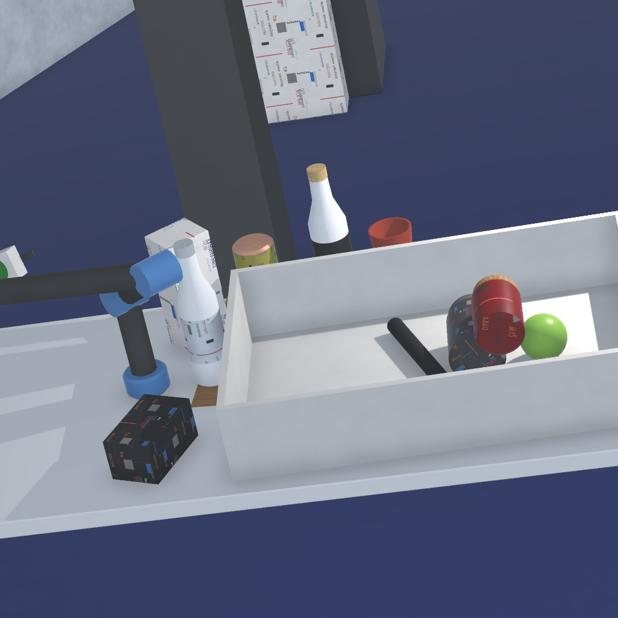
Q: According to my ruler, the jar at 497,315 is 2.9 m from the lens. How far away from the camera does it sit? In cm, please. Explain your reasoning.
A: Depth = 290.0 cm (from the question)
Answer: 290.0 cm
